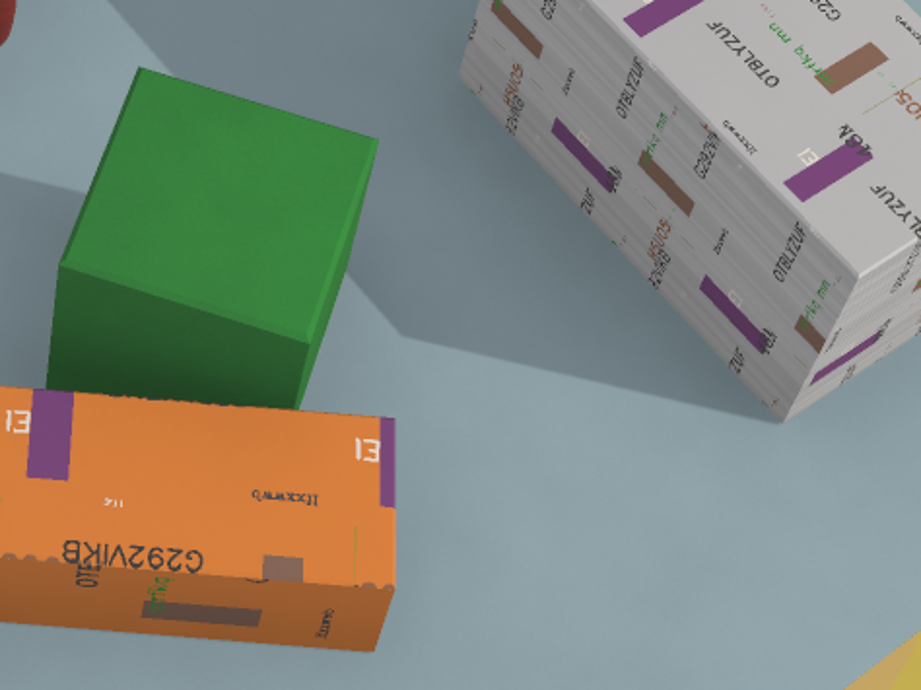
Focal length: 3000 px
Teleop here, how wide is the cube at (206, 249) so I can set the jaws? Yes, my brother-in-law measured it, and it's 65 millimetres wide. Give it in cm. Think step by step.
Physical size = 6.5 cm (as stated)
No estimate is needed, so the answer is 6.5 cm.
